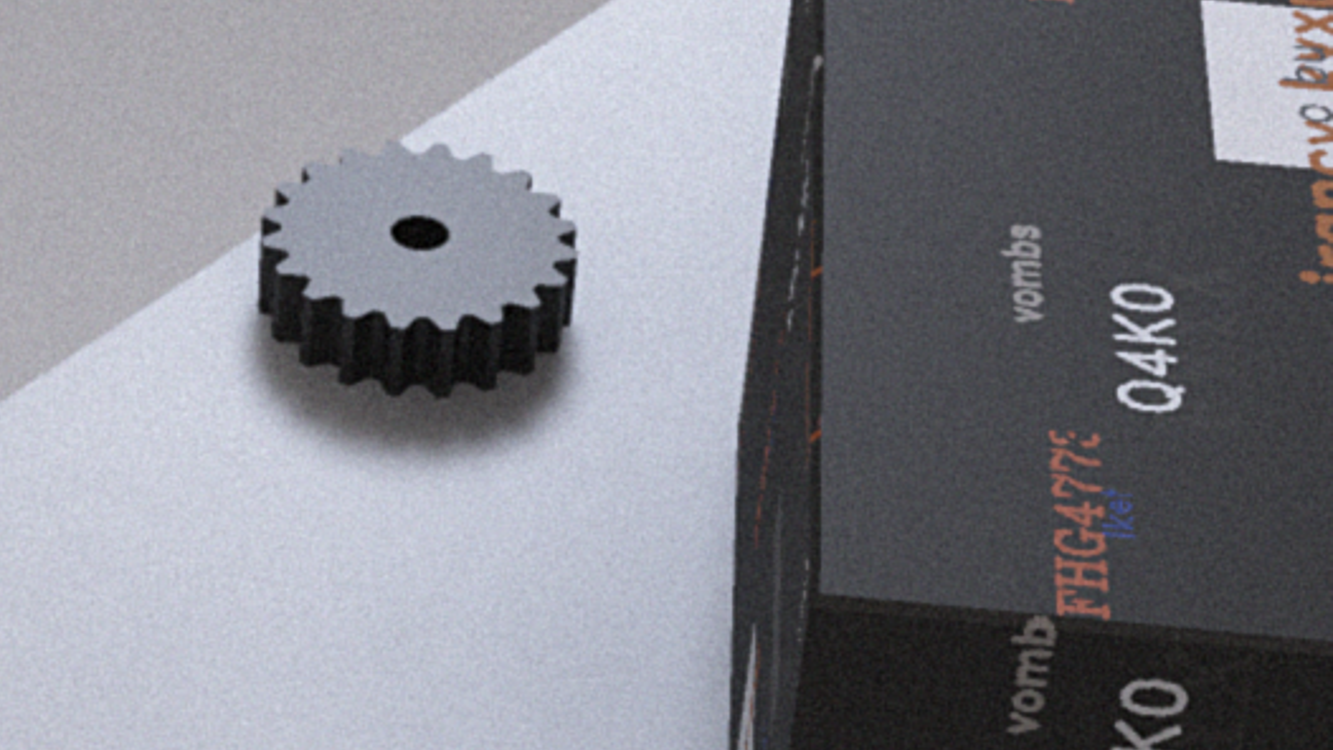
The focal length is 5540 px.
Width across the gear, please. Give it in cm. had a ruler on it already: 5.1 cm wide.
Edge to edge, the gear spans 5.1 cm.
